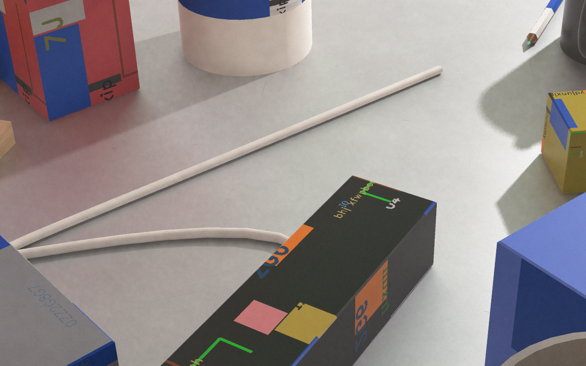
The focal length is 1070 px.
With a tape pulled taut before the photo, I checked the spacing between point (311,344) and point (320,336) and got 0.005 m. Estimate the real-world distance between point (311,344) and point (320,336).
0.005 m
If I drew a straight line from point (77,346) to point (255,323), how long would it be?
0.06 m
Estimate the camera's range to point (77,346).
0.35 m
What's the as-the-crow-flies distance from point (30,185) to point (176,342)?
0.132 m
